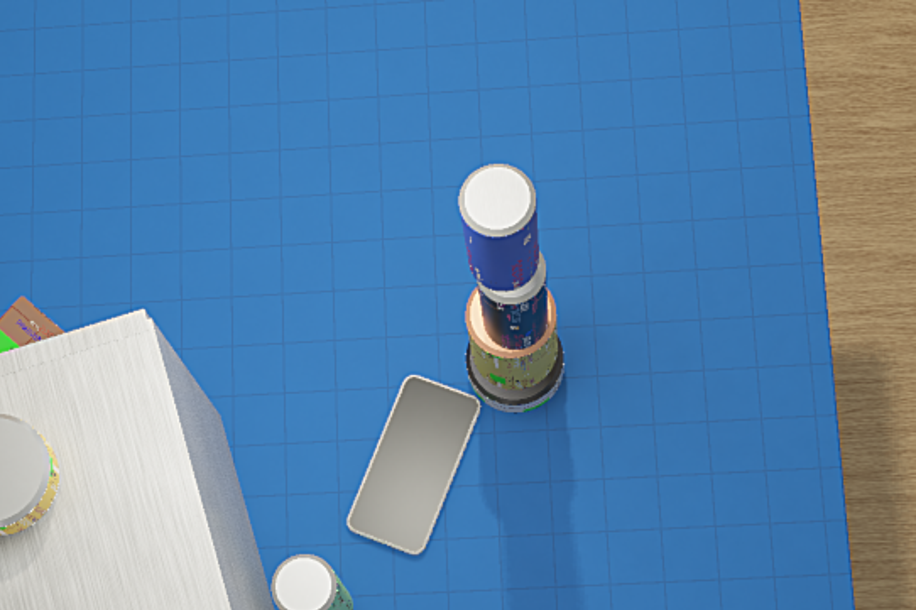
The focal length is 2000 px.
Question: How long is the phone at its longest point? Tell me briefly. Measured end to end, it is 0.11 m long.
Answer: It's 0.11 m.

